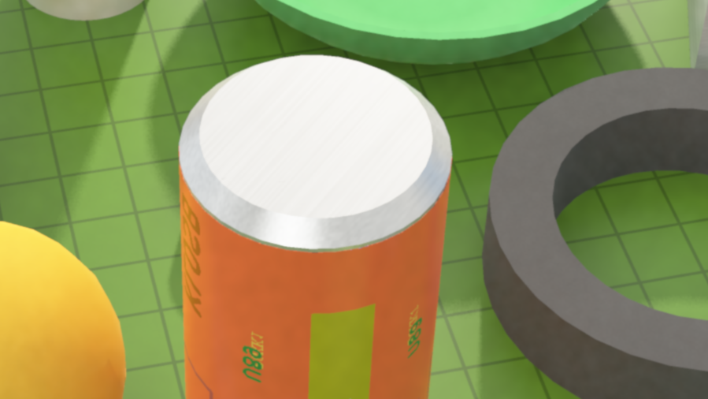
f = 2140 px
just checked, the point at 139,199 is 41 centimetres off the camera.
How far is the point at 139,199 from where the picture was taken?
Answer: 41 centimetres.
